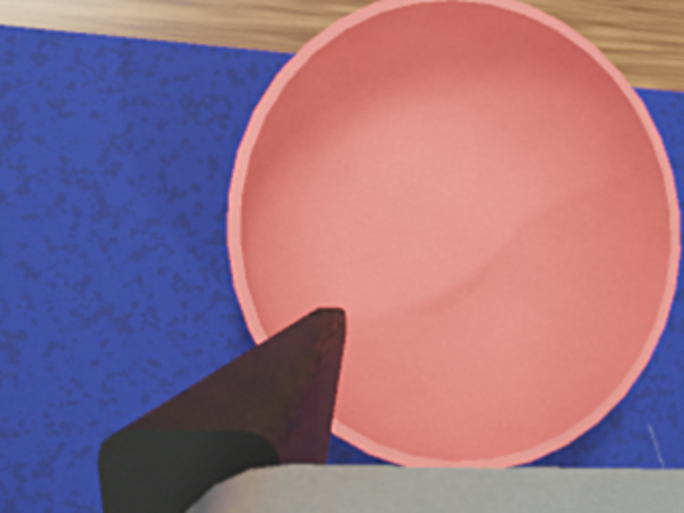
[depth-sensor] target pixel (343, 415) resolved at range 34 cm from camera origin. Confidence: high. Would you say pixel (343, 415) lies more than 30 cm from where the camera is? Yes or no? yes
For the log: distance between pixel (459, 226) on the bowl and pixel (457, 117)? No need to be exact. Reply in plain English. From pixel (459, 226) on the bowl to pixel (457, 117) it is 5 cm.
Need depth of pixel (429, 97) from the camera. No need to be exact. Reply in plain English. The z-distance from the camera to pixel (429, 97) is 39 cm.
